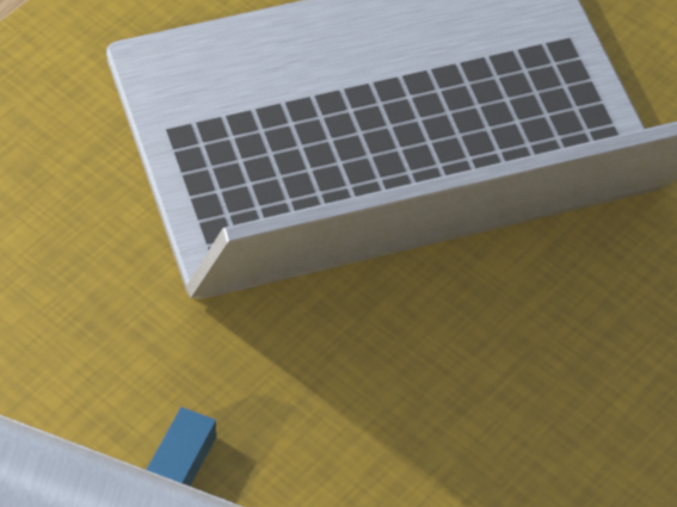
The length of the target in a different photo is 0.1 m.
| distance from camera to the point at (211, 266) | 1.2 m |
